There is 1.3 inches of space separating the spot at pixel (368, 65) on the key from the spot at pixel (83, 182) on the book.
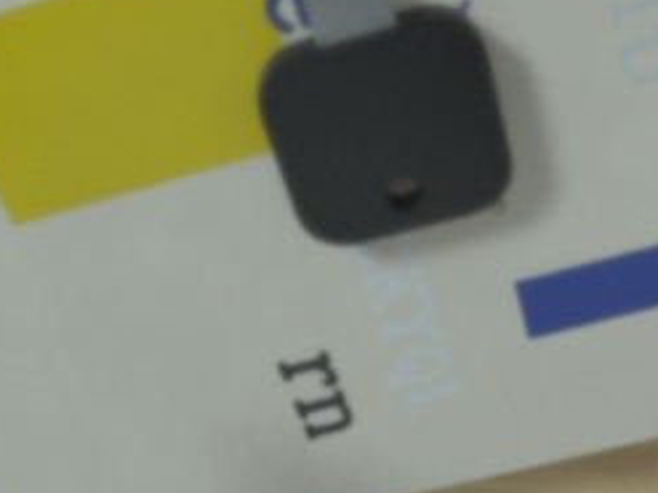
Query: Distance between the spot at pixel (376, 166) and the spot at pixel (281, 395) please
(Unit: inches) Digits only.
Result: 1.4
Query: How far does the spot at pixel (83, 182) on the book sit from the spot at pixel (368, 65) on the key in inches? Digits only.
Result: 1.3
